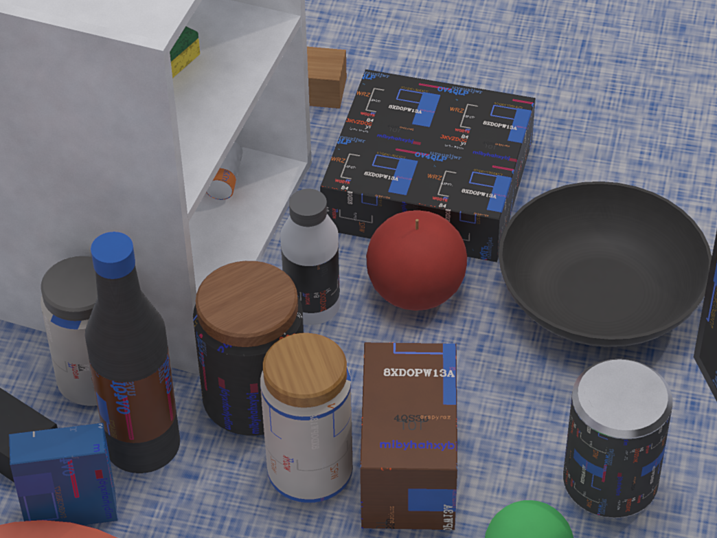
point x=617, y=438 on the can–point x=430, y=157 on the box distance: 37cm.
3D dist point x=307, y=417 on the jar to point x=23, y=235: 29cm.
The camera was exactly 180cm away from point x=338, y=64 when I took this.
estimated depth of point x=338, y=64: 180cm.
